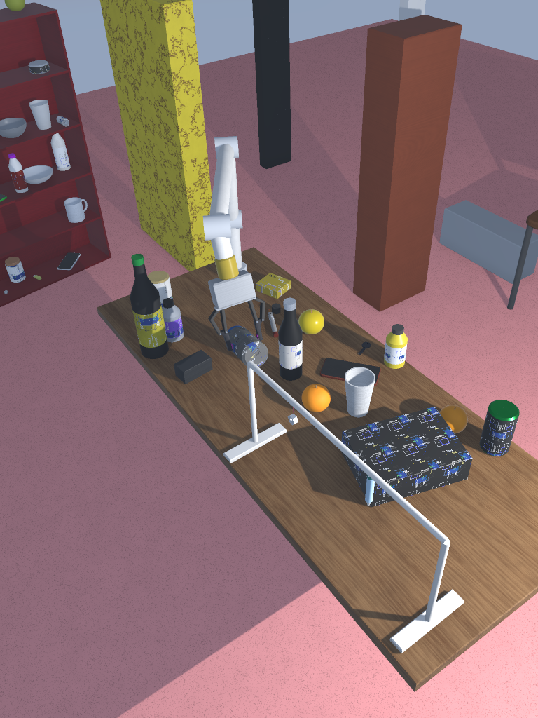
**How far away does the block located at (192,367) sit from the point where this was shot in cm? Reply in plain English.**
I'd say 172.5 centimetres.

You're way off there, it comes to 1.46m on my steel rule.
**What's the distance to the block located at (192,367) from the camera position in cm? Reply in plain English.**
146 centimetres.

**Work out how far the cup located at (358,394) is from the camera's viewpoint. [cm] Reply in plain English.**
The camera is 132.4 centimetres from the cup located at (358,394).

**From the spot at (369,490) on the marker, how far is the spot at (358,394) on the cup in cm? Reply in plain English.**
I get 33.4 centimetres.

